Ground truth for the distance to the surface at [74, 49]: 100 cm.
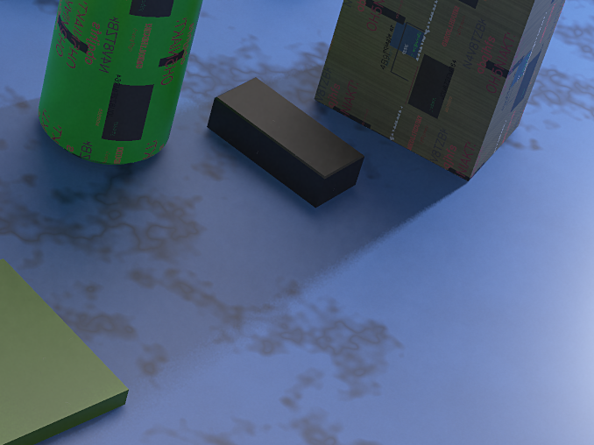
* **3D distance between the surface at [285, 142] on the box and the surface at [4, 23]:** 16.4 cm
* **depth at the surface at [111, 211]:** 101.5 cm
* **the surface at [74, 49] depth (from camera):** 100 cm
